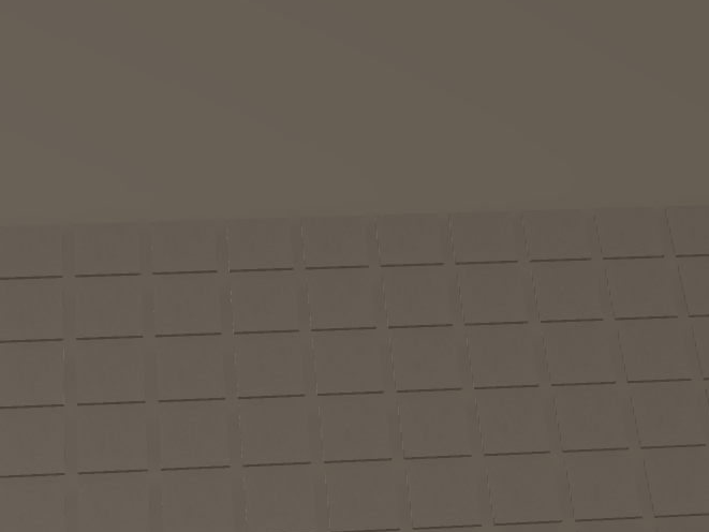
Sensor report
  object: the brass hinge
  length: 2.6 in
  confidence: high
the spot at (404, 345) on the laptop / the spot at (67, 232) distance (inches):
4
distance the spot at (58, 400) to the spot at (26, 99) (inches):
4
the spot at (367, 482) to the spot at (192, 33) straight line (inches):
6
